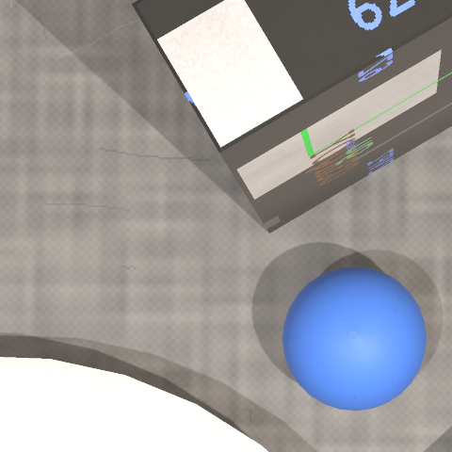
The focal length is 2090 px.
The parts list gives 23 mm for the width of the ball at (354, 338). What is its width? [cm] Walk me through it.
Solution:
Actual size ≈ 2.3 cm (your figure)
So the width is 2.3 cm.
